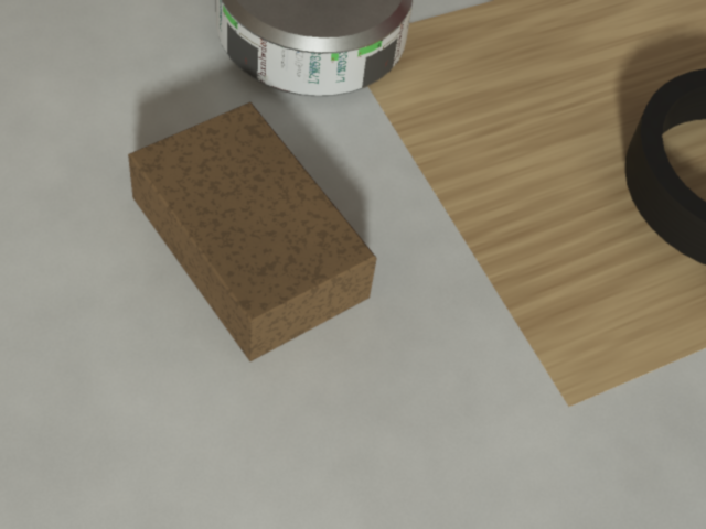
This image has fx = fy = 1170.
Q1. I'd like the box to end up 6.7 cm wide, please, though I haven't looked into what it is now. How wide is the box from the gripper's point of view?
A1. 5.9 cm

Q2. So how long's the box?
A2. 9.1 cm

